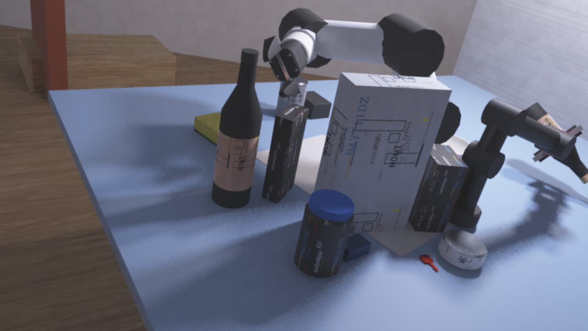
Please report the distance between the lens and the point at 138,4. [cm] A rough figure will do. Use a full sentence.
The z-distance from the camera to the point at 138,4 is 372 cm.
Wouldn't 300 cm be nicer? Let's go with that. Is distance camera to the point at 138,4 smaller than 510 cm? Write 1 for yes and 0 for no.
1
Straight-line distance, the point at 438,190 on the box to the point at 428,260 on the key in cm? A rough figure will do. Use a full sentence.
From the point at 438,190 on the box to the point at 428,260 on the key it is 14 cm.
